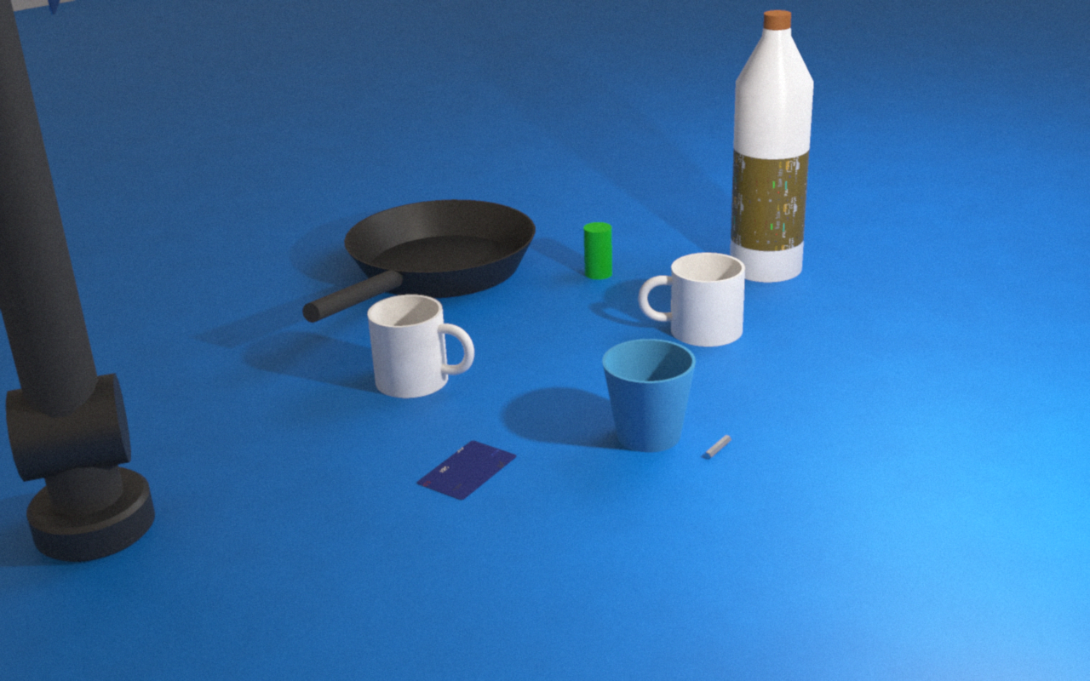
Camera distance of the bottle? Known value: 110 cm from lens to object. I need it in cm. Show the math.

Distance from the camera ≈ 110.0 cm, as given
So the depth is 110.0 cm.
